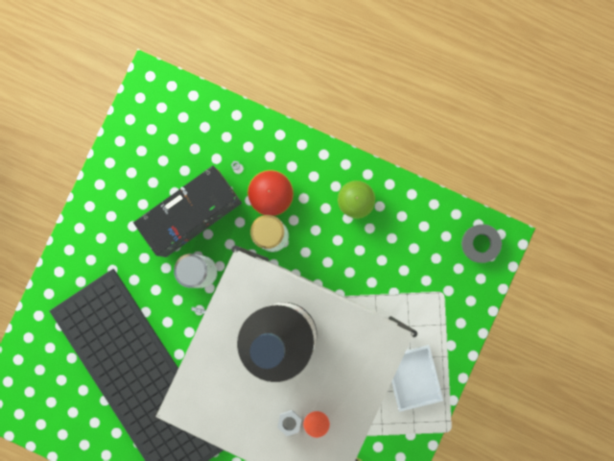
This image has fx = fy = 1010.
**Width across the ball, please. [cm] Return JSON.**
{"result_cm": 2.9}

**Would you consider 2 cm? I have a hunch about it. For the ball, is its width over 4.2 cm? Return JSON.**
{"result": false}

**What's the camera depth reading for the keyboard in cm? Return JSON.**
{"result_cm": 169.9}

